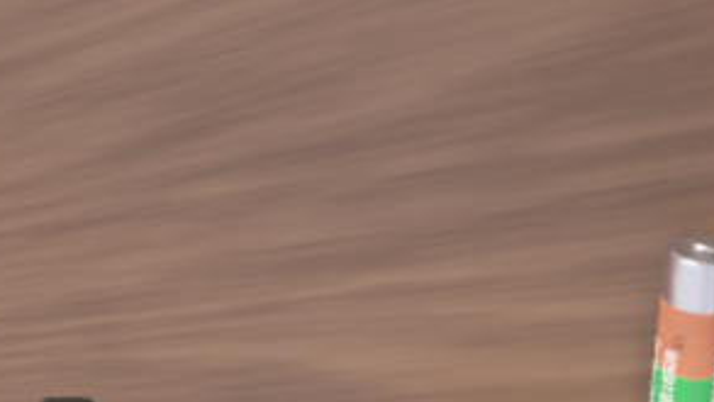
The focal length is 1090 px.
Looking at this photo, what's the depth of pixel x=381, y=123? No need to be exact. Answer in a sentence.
The camera is separated from pixel x=381, y=123 by 9 inches.
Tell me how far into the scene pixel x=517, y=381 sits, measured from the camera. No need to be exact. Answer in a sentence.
The camera is separated from pixel x=517, y=381 by 10 inches.
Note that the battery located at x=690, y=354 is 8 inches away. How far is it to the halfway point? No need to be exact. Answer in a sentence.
Going by the figure you gave, it's 4 inches.
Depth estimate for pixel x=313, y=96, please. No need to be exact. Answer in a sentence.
Pixel x=313, y=96 is at a depth of 10 inches.
